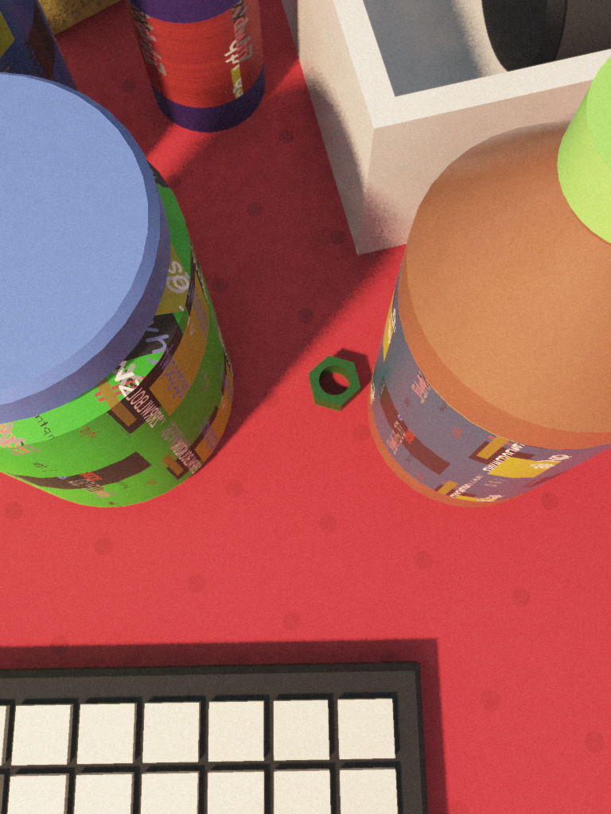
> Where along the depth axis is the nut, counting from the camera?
25.6 centimetres
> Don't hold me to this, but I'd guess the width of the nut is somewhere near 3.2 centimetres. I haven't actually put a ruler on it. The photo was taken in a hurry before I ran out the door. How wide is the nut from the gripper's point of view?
1.6 centimetres
